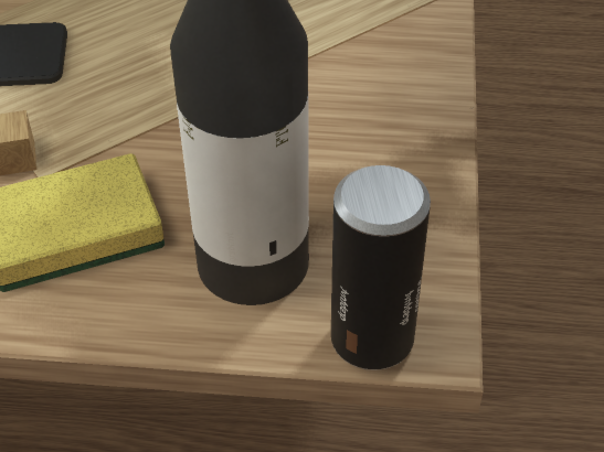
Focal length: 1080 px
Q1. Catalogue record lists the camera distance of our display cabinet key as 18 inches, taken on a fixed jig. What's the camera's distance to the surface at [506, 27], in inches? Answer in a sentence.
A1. I'd estimate 94.4 inches.

